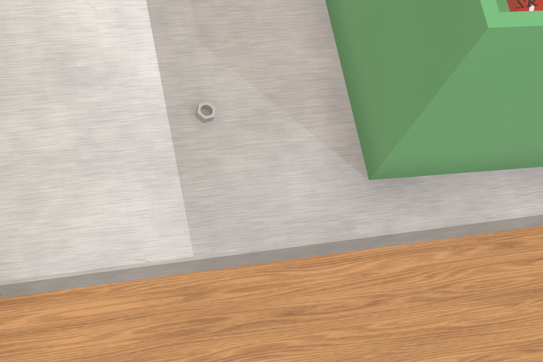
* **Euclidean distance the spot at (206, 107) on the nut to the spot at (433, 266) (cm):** 79.7
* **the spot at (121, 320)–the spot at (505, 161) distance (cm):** 68.8
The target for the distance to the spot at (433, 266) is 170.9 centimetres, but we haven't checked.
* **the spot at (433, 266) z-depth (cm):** 172.9
